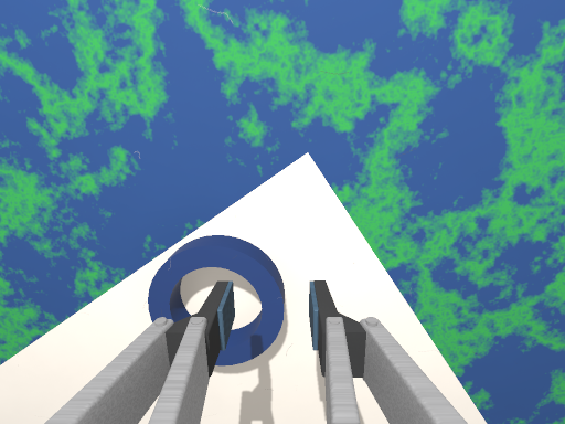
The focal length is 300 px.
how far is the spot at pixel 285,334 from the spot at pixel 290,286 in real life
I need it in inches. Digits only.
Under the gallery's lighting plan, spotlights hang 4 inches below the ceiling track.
1.9
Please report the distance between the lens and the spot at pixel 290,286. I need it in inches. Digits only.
10.3
